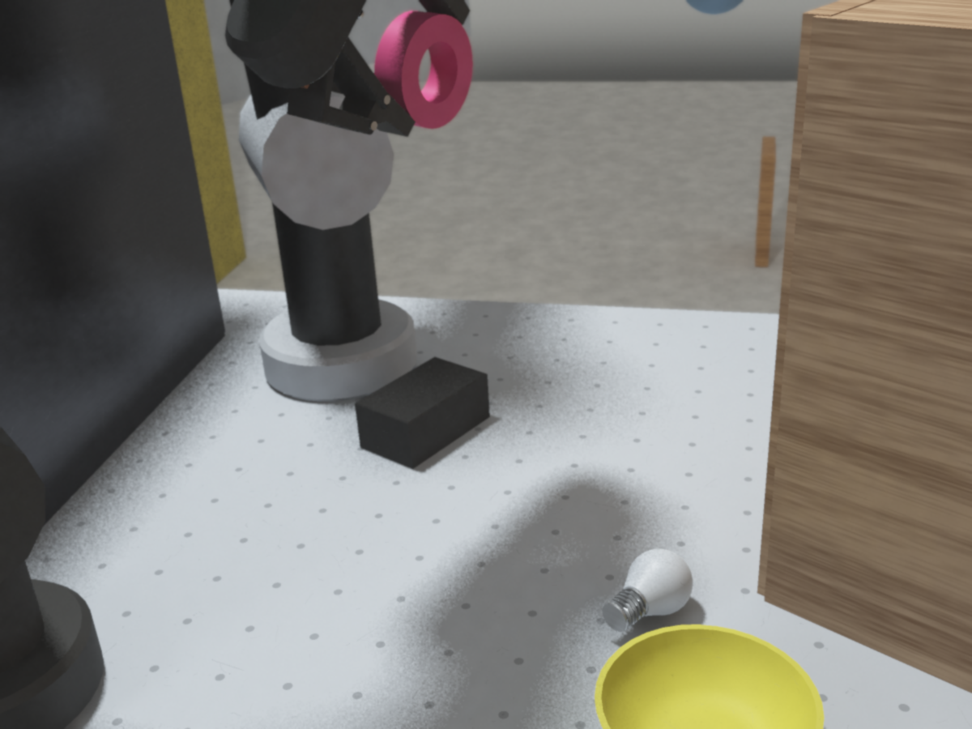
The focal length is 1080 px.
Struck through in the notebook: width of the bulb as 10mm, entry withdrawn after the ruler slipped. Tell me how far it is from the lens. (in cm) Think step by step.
Physical size ≈ 2.8 cm
Edges: (634, 561), (654, 614)
Apparent size = √((654 - 634)² + (614 - 561)²) = 57 px
Distance = focal length · physical size / apparent size = 1080 · 2.8 / 57 = 53.1 cm
